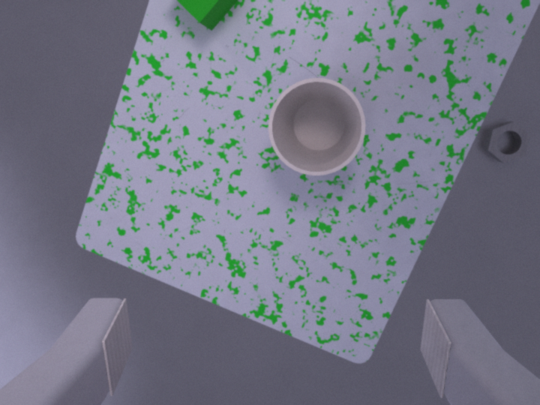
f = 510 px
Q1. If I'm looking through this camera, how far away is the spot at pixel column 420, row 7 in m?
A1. 0.452 m

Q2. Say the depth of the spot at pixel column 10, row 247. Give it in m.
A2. 0.544 m

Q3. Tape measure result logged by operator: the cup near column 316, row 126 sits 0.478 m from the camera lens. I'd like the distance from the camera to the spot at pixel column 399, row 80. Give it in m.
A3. 0.466 m

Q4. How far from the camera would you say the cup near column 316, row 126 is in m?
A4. 0.478 m

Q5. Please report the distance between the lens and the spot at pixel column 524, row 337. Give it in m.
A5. 0.494 m

